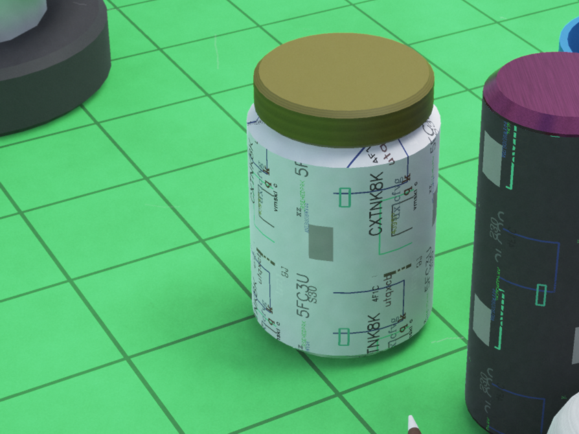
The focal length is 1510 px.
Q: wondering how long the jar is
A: 12.2cm
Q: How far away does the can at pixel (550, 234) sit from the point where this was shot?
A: 48.1cm
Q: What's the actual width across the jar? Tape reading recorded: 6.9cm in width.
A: 6.9cm
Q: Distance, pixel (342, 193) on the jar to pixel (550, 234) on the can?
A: 8.4cm
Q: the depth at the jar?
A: 52.7cm
